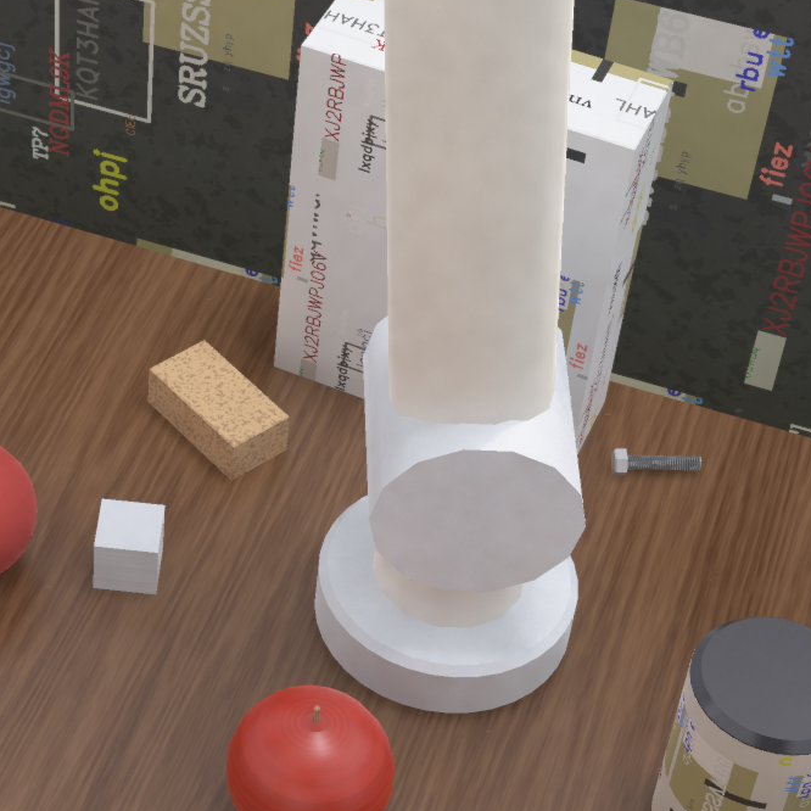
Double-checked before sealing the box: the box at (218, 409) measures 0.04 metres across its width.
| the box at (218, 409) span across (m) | 0.04 |
